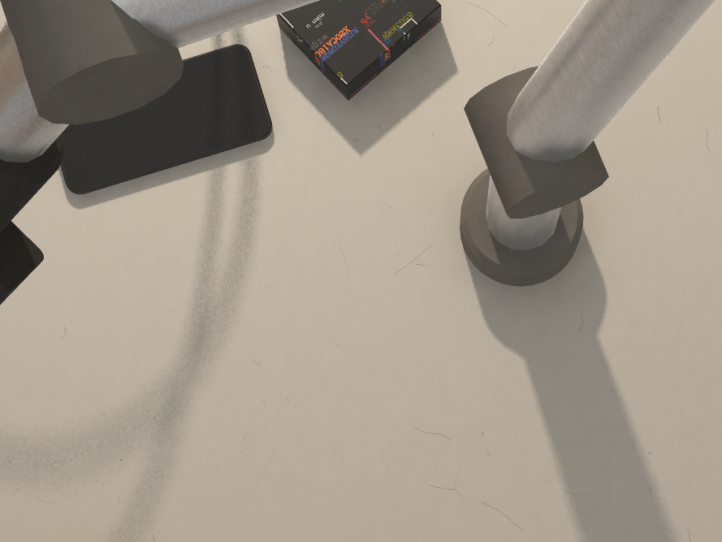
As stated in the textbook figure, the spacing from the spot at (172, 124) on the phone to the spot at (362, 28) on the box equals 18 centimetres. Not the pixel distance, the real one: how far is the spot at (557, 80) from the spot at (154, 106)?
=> 49 centimetres
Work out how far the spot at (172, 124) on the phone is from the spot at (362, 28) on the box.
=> 18 centimetres
